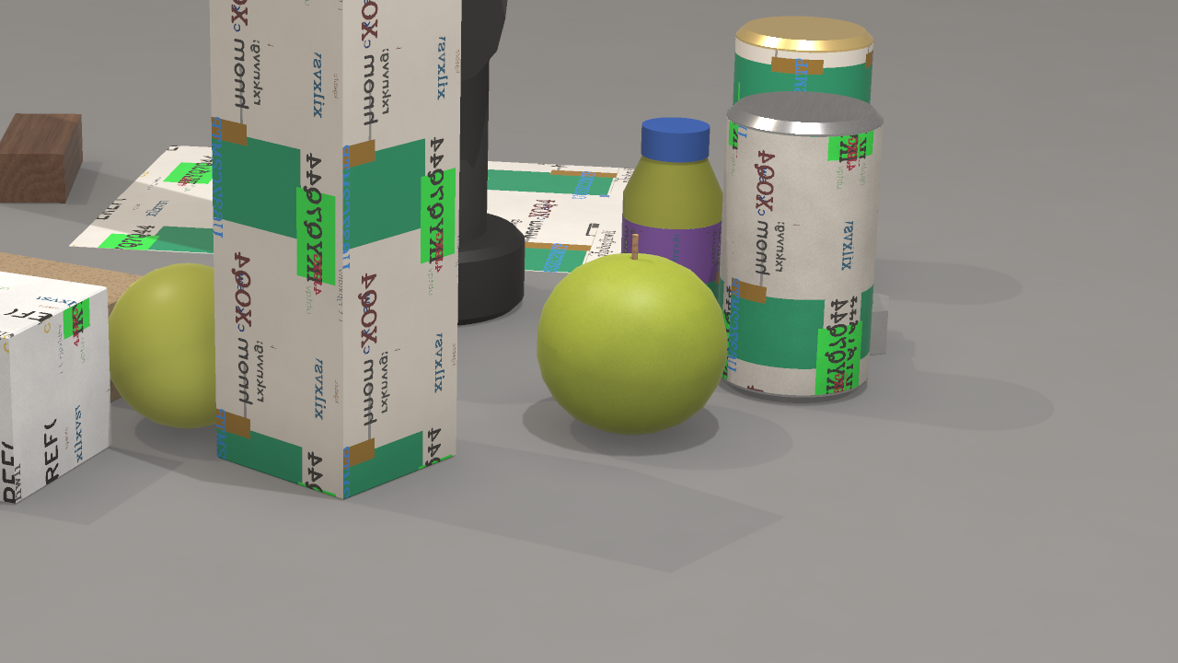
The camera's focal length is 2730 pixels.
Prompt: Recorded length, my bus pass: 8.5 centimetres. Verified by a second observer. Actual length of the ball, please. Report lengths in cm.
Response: 6.2 centimetres

